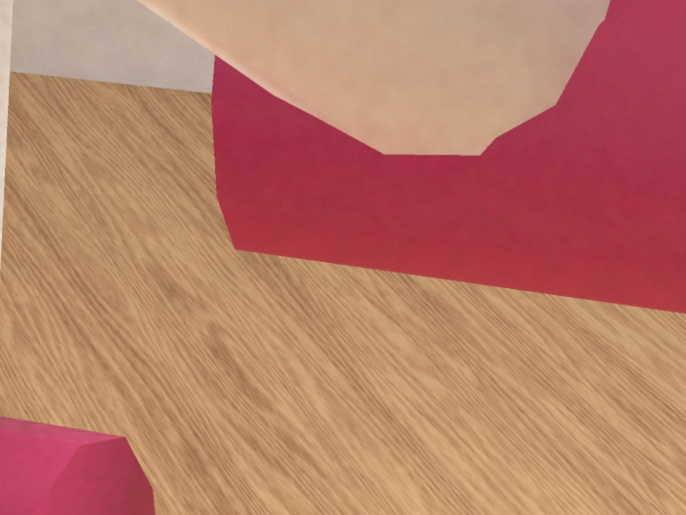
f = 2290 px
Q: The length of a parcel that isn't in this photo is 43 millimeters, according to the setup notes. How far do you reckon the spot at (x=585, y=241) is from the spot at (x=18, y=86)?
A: 2472 millimeters.
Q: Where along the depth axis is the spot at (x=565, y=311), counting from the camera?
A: 2336 millimeters.
